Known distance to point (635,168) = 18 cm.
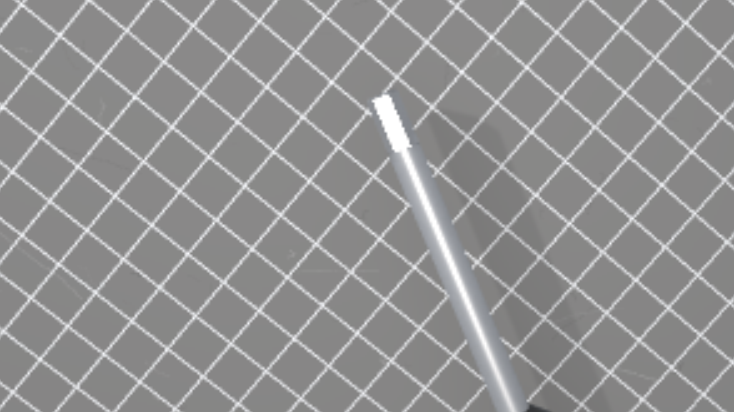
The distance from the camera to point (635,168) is 18 cm.
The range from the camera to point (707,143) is 17.8 cm.
